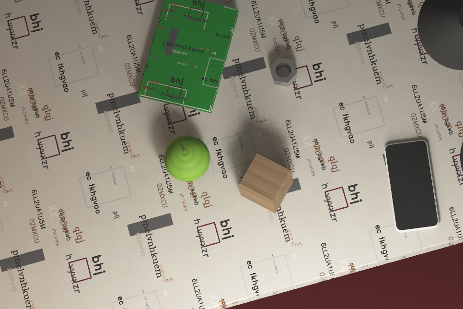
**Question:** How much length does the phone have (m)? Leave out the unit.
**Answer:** 0.14

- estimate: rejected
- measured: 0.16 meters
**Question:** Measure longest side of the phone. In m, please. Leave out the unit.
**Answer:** 0.16

